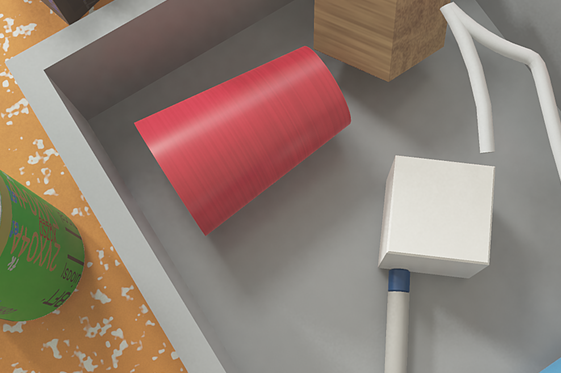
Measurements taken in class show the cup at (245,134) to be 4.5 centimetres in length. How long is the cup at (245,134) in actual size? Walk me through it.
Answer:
True size ≈ 4.5 cm (as stated)
There's nothing to calculate: the length is 4.5 cm.
